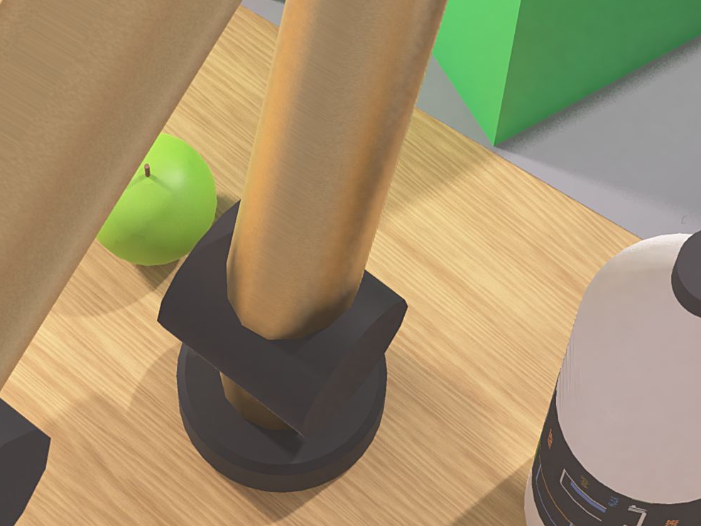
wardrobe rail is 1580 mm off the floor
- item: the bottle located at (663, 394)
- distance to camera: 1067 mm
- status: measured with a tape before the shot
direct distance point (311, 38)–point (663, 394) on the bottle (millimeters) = 195
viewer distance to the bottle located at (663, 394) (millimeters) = 1067
